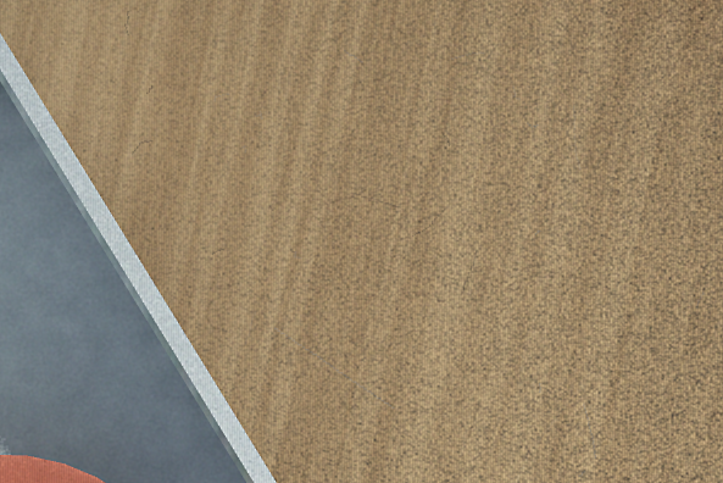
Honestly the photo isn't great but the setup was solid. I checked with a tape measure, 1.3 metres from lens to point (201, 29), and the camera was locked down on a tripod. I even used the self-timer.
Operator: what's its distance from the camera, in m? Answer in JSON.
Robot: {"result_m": 1.3}
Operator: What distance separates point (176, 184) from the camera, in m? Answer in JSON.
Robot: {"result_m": 1.3}
